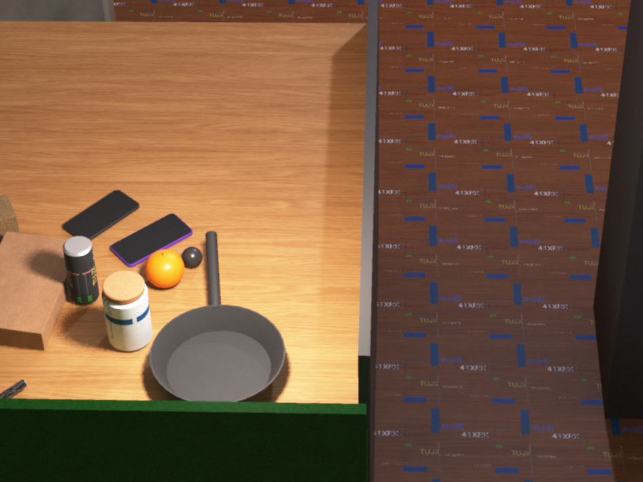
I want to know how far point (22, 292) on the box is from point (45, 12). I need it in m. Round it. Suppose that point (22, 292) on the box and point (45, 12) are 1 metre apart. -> 1 metre
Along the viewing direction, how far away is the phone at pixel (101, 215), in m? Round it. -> around 2.5 metres
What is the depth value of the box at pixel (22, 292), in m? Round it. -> around 2.4 metres
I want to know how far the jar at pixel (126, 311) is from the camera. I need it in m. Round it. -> around 2.3 metres
